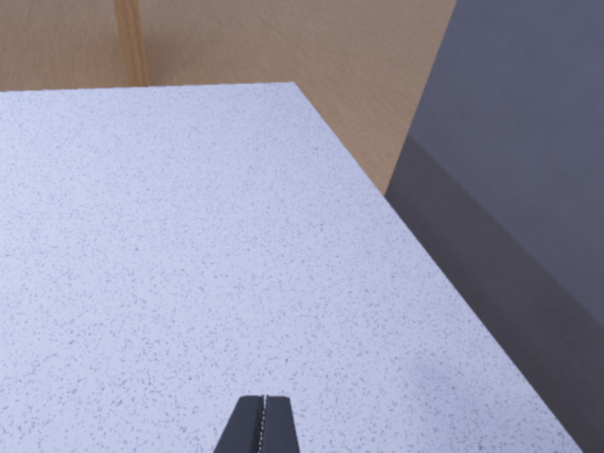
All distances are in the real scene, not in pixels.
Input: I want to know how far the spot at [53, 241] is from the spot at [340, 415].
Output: Approximately 27.8 centimetres
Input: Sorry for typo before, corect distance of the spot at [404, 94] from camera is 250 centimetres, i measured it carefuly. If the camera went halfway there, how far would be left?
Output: 125 centimetres
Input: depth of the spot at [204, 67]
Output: Approximately 237.6 centimetres
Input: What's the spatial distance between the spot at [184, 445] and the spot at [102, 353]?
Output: Approximately 8.9 centimetres
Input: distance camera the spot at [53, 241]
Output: Approximately 33.7 centimetres
